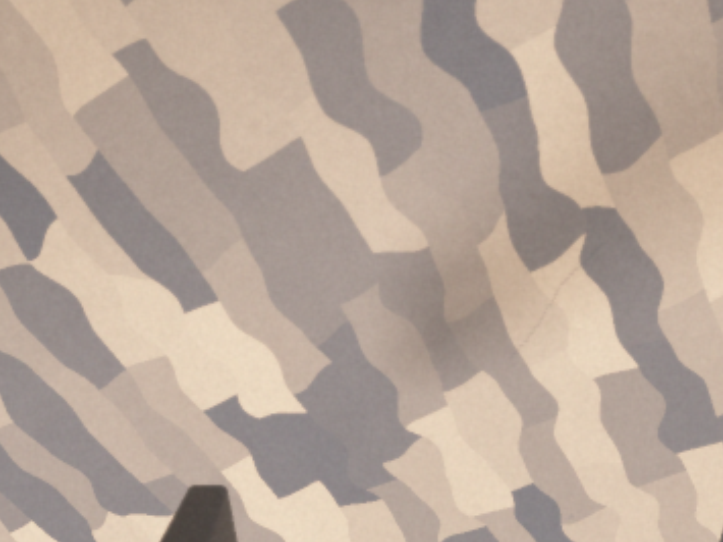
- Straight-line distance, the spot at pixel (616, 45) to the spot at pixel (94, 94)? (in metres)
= 0.079
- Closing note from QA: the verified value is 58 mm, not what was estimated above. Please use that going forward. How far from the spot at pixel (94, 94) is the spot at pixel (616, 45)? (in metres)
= 0.058
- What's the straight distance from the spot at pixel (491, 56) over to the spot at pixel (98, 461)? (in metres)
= 0.082
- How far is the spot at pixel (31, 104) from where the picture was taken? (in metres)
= 0.075
